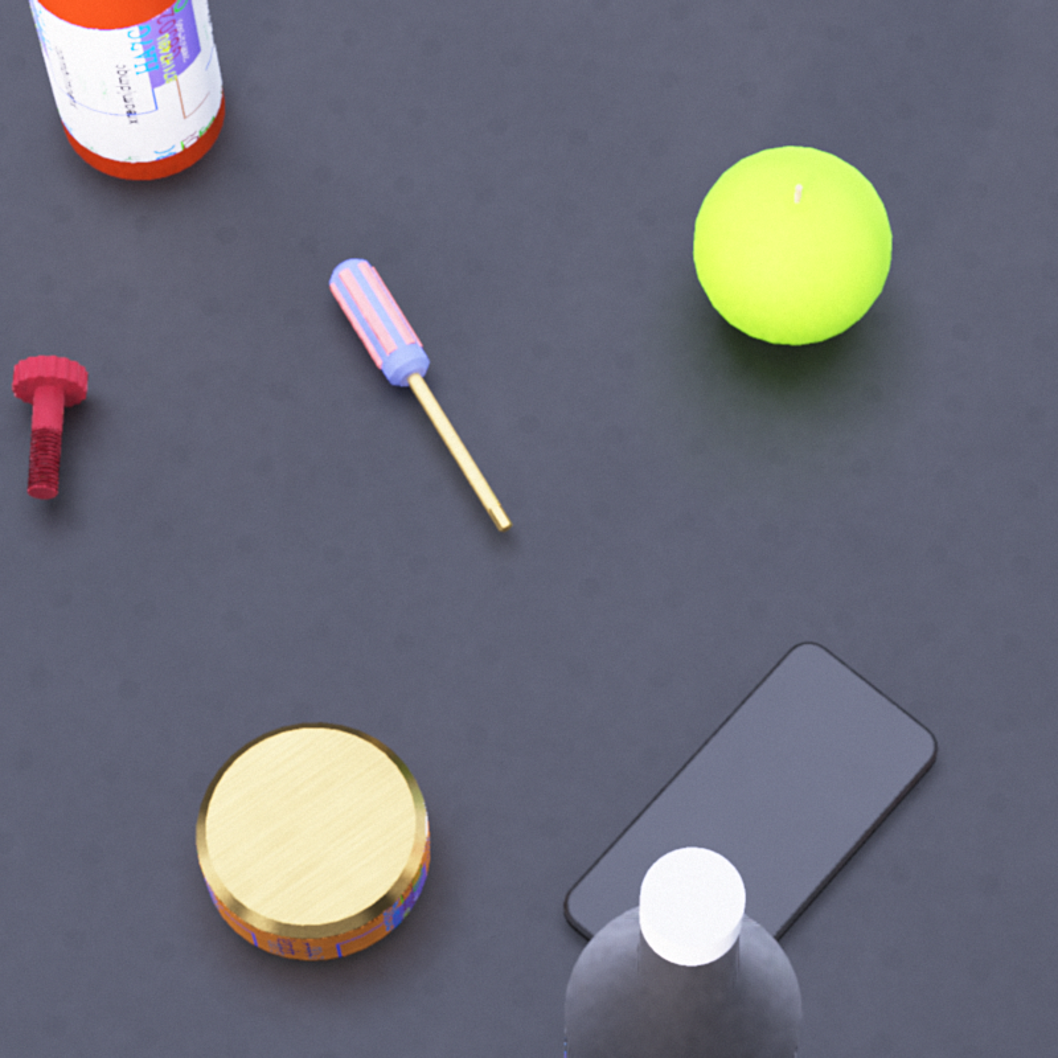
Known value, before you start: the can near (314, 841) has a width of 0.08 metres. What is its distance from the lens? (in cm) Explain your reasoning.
Real size = 8.0 cm (from the question)
Endpoints: (197, 841), (429, 841)
Size in pixels = 429 - 197 = 232 px
Focal length ≈ 3470 px
Depth = focal length * real size / size in pixels = 3470 * 8.0 / 232 = 119.7 cm
